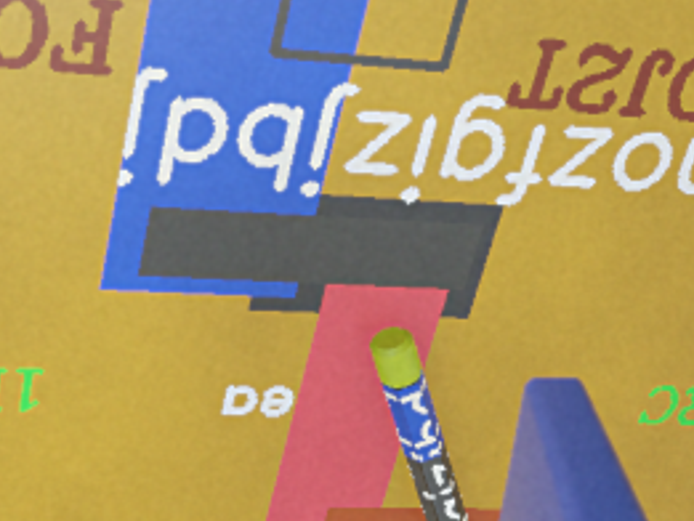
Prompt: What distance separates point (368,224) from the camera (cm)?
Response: 26.4 cm

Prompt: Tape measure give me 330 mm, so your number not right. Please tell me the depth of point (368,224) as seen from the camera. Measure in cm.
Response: 33 cm

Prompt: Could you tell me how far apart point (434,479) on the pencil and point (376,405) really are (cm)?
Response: 2.4 cm

